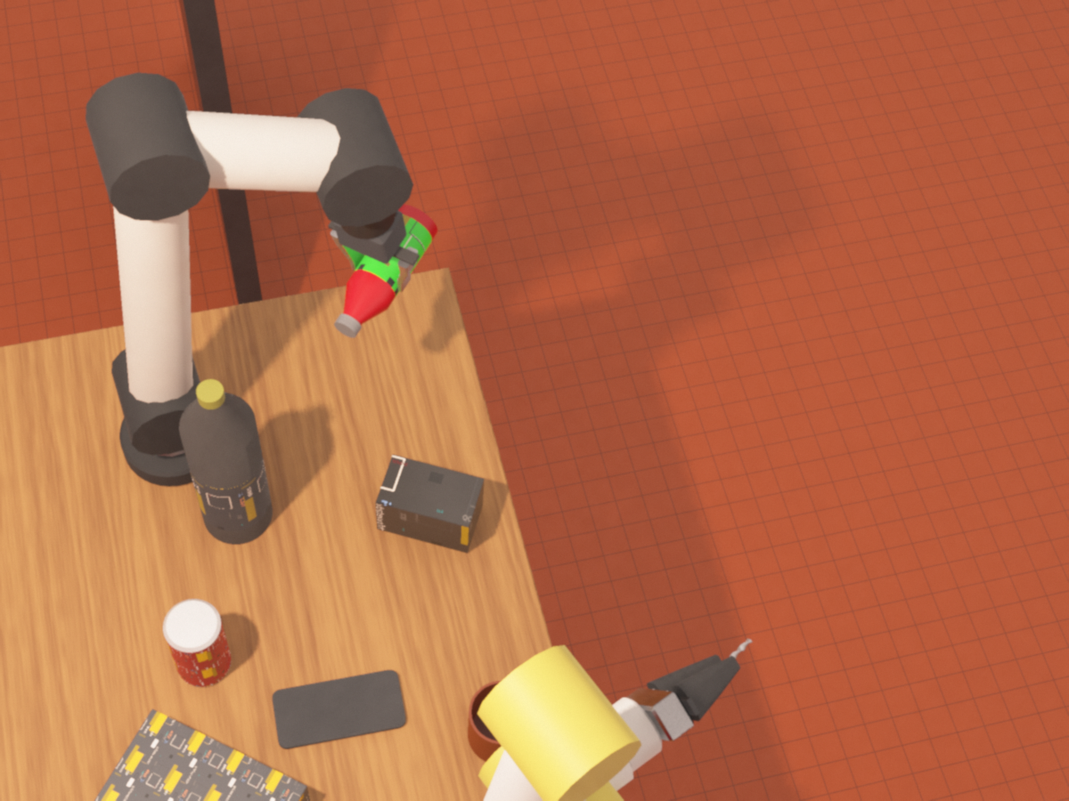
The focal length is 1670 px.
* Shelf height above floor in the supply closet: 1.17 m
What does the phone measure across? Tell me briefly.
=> That'd be about 0.07 m.
